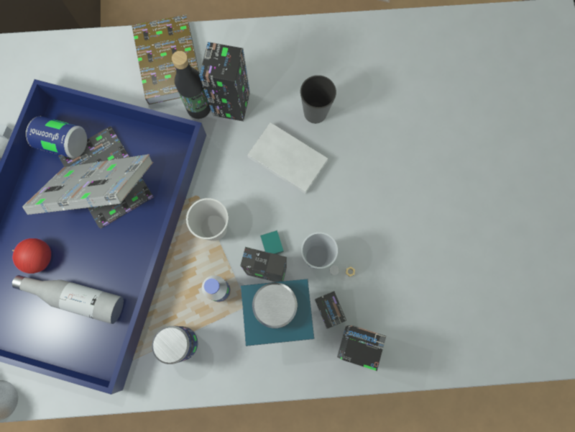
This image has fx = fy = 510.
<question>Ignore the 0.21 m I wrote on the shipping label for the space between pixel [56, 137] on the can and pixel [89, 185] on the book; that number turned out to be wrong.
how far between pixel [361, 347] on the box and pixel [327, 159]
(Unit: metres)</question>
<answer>0.432 m</answer>
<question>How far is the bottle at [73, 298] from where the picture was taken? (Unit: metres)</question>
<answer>1.078 m</answer>
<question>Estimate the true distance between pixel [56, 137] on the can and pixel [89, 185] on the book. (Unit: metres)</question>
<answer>0.162 m</answer>
